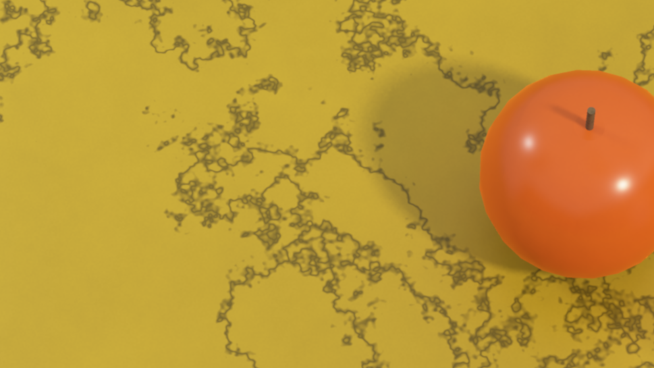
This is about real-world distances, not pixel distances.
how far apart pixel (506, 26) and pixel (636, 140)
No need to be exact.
4 inches

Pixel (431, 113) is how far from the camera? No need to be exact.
37 inches

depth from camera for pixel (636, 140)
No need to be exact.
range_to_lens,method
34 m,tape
I think there's been a mix-up: it looks like 34 inches, not 34 m.

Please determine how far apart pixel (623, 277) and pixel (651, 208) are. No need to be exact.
2 inches

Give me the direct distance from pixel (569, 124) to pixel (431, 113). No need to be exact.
3 inches

